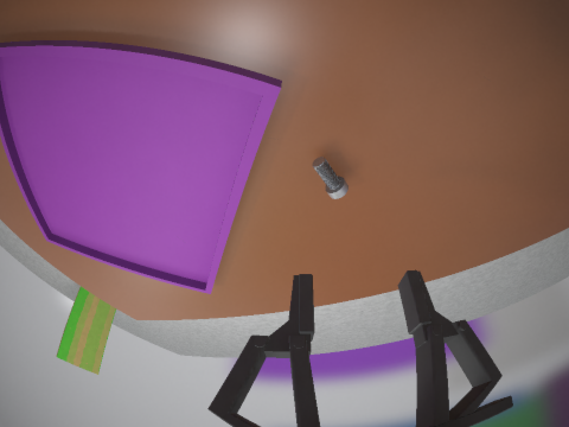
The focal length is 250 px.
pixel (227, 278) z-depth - 0.293 metres
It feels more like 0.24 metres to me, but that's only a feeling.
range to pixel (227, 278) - 0.293 metres
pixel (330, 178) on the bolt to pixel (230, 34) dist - 0.108 metres
